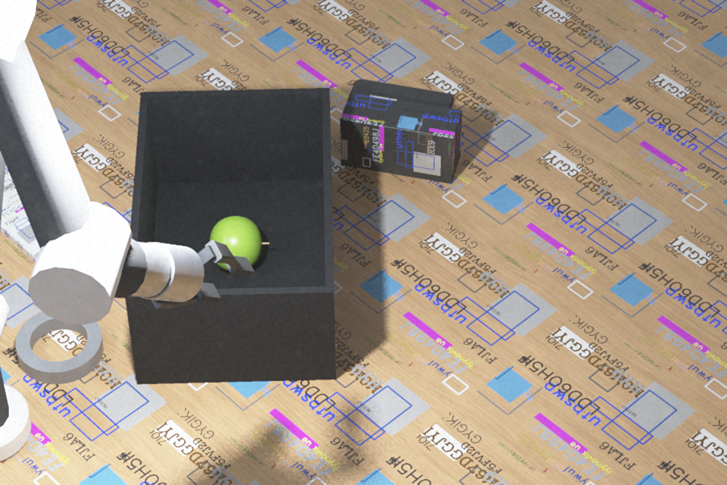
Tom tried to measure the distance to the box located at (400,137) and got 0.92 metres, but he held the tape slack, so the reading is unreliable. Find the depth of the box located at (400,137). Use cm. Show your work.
True span ~ 10.7 cm
Edges: (394, 173), (406, 101)
Span in the image = sqrt((406 - 394)**2 + (173 - 101)**2) = 73 px
Focal length ~ 1980 px
Distance = focal length * true span / span in the image = 1980 * 10.7 / 73 = 290.2 cm
